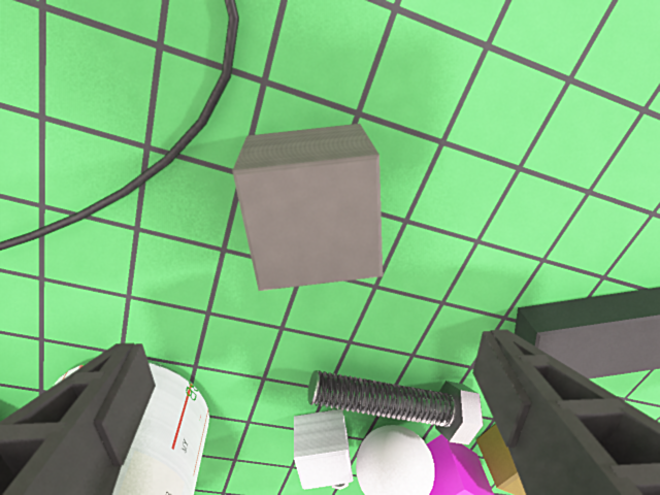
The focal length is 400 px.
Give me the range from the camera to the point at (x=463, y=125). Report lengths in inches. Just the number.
5.7

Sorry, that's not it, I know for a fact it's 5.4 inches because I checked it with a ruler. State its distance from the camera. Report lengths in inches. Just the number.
5.4

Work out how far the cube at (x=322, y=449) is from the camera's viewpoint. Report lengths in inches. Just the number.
7.2

